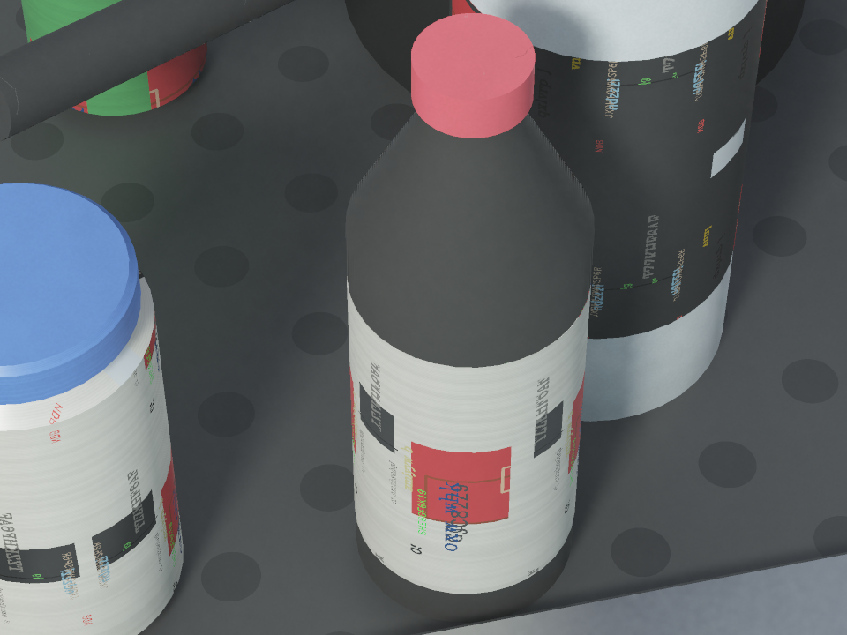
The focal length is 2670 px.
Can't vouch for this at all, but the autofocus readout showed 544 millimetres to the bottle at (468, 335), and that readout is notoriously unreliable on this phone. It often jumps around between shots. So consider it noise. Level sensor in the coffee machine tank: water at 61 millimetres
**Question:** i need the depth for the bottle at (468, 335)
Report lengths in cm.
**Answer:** 67.6

